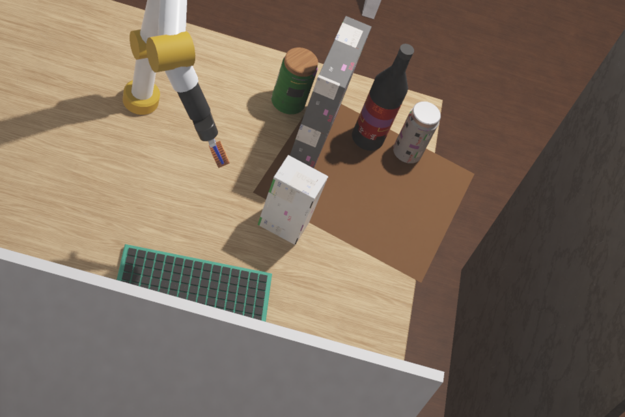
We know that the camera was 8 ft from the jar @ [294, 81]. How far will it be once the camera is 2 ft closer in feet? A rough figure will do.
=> 6 ft.
